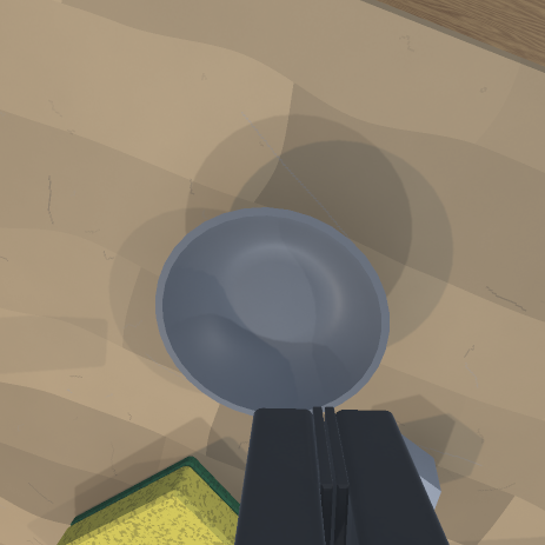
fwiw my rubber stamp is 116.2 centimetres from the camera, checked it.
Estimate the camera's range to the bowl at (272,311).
About 19.4 centimetres

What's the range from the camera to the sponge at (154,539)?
About 23 centimetres

